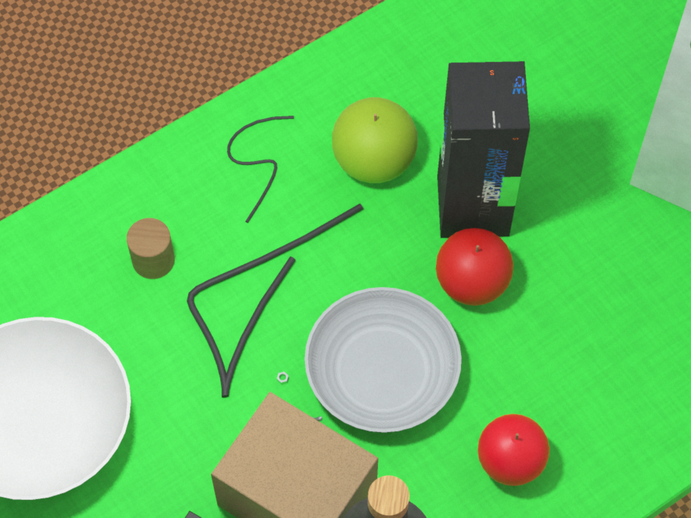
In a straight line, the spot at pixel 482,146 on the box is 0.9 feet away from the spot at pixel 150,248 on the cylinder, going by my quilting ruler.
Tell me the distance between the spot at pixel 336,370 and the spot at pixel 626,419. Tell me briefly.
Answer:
I get 0.7 feet.
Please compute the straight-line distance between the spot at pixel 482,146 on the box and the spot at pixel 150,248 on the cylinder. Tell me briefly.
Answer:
0.9 feet
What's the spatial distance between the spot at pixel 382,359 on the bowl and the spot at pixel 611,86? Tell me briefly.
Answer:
Straight line: 1 foot.
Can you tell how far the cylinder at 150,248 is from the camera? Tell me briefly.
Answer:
4.4 feet from the camera.
